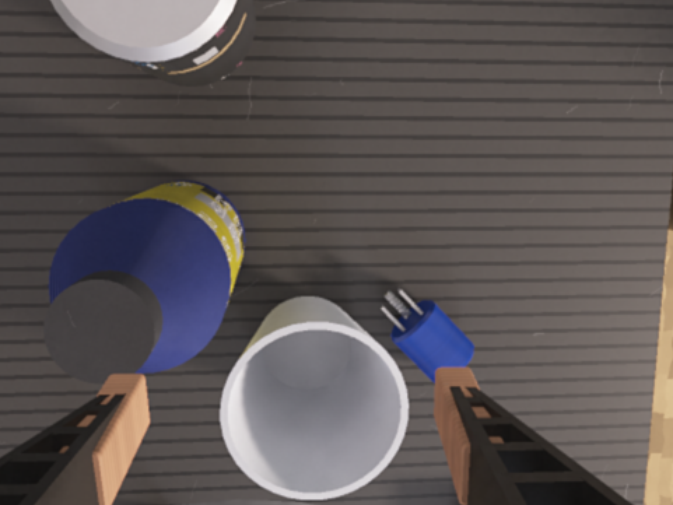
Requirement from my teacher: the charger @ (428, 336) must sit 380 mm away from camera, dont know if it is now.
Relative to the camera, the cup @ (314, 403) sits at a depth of 352 mm.
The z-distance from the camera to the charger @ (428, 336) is 341 mm.
